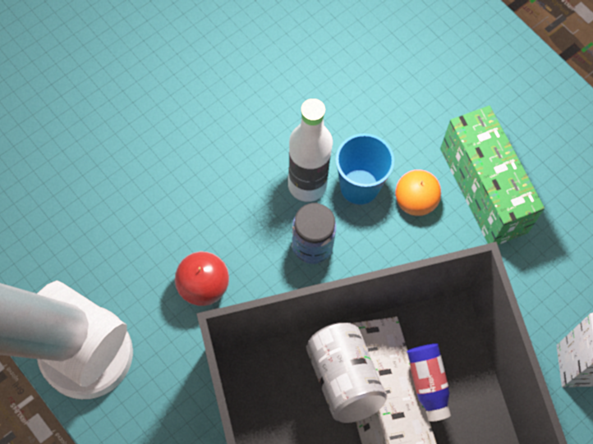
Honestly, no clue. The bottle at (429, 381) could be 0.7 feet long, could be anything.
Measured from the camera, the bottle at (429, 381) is 4.1 feet away.
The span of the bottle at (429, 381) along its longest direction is 0.3 feet.
